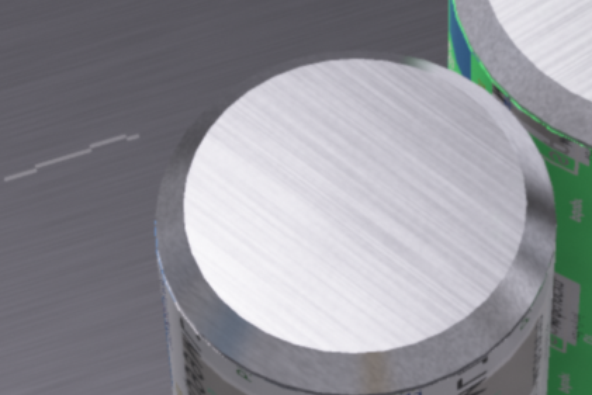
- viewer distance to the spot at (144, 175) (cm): 67.7
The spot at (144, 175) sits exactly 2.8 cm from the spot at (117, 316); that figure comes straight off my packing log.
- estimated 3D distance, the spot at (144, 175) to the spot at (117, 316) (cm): 2.8
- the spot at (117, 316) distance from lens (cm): 65.8
